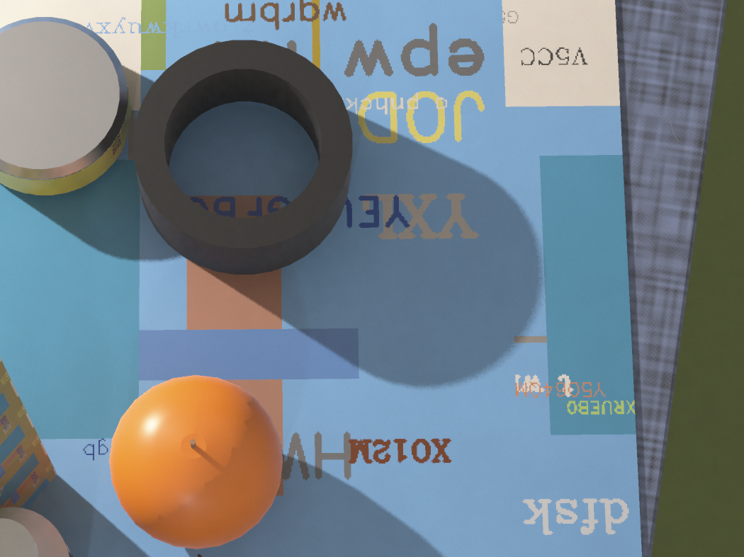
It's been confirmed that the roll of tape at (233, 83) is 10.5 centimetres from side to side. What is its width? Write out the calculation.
True span ≈ 10.5 cm, as given
So the width is 10.5 cm.
